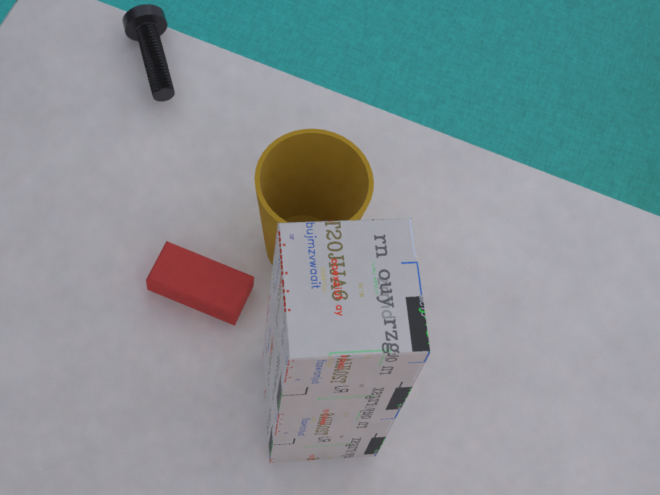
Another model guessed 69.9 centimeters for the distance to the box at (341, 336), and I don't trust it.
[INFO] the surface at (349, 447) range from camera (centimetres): 64.6
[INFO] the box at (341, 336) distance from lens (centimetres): 50
